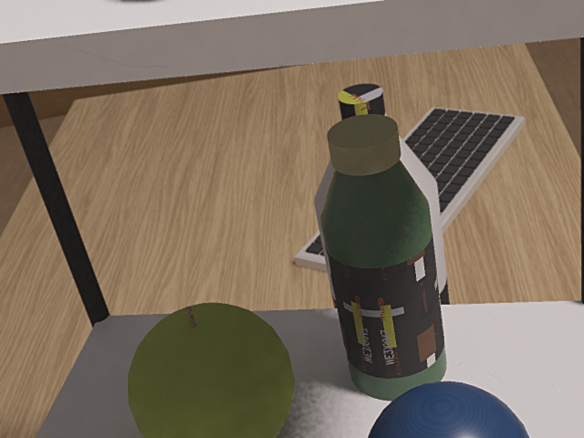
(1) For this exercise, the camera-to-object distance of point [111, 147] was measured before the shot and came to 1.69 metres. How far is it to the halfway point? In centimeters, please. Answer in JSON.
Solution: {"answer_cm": 84.5}
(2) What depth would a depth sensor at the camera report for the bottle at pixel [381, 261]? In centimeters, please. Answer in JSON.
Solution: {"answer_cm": 49.3}
